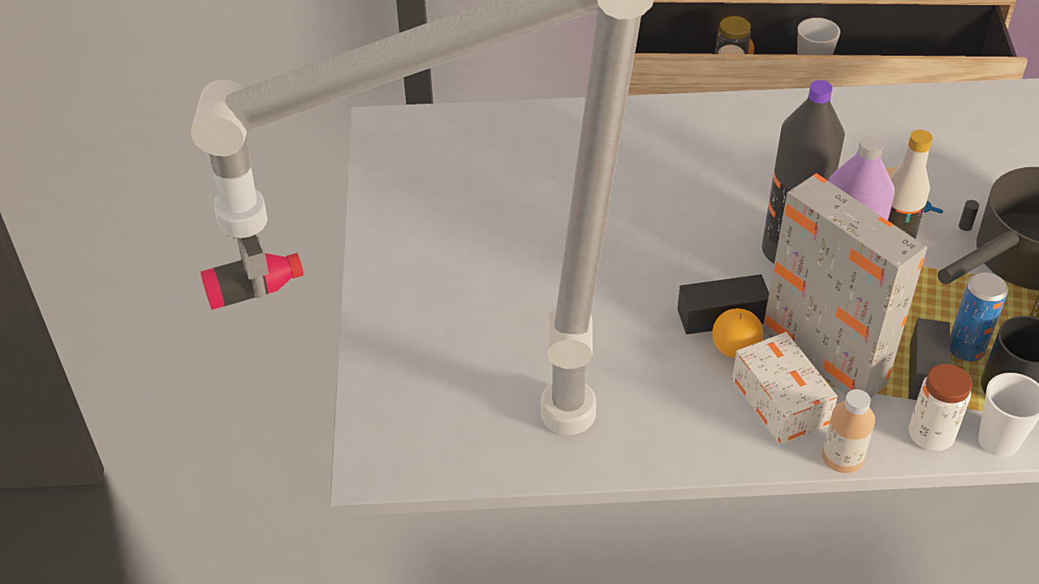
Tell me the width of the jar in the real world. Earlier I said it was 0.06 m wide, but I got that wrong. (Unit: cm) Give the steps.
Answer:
Depth ≈ 175.5 cm
Edges: (917, 399), (964, 415)
Apparent size = √((964 − 917)² + (415 − 399)²) = 50 px
Focal length ≈ 1360 px
Real size = depth × apparent size ÷ focal length = 175.5 × 50 ÷ 1360 = 6.5 cm
